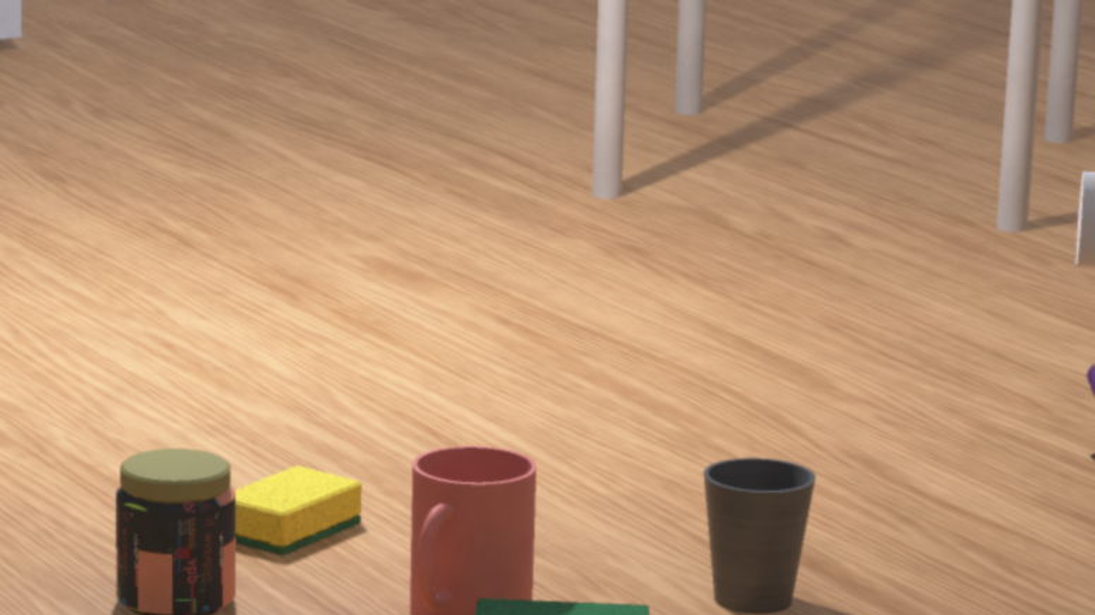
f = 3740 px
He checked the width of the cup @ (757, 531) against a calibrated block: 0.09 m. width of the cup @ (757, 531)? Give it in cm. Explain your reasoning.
True size ~ 9.0 cm (from the question)
There's nothing to calculate: the width is 9.0 cm.
